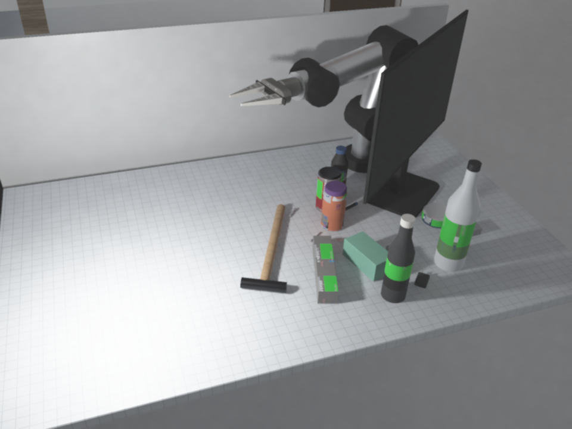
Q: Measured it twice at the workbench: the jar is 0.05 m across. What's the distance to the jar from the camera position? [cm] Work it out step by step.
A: Actual size = 5.0 cm (your figure)
Edge pixels: (322, 204), (345, 207)
Size in pixels = √((345 − 322)² + (207 − 204)²) = 23 px
Focal length ≈ 580 px
Distance from the camera = focal length × actual size / size in pixels = 580 × 5.0 / 23 = 126.1 cm
